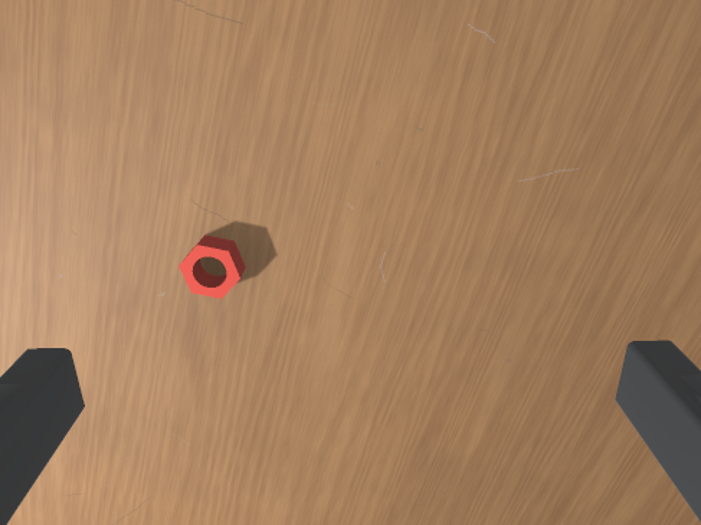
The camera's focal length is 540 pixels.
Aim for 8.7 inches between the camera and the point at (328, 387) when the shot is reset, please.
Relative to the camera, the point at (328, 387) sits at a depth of 11.8 inches.
